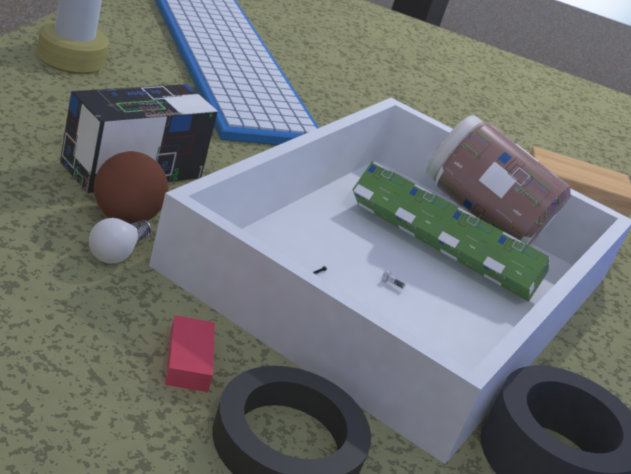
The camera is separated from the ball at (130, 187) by 82.8 centimetres.
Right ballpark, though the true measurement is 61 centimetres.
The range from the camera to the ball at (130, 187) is 61 centimetres.
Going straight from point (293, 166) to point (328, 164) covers 6 centimetres.
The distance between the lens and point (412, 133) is 80.2 centimetres.
